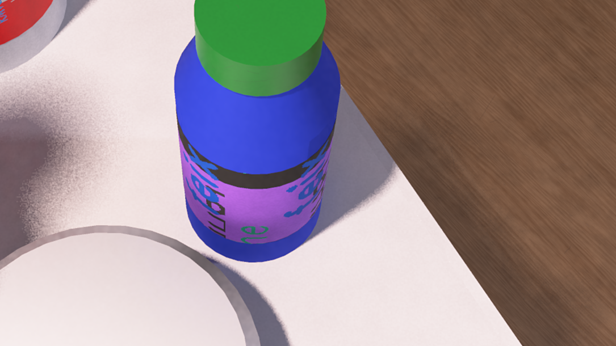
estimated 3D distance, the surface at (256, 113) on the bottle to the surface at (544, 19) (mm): 1819
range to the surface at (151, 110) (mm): 340
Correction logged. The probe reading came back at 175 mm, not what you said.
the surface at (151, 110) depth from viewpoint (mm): 175
